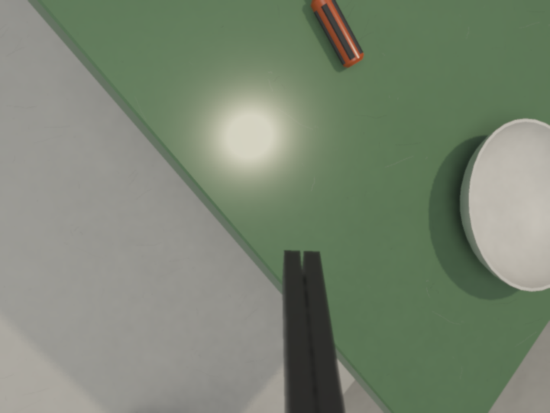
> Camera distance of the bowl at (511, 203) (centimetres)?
In camera coordinates, the bowl at (511, 203) has a depth of 51.4 cm.
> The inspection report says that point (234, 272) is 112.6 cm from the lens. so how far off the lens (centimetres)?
The z-distance from the camera to point (234, 272) is 112.6 cm.
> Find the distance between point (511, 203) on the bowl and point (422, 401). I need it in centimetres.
In the real scene, point (511, 203) on the bowl and point (422, 401) are separated by 24 cm, point to point.
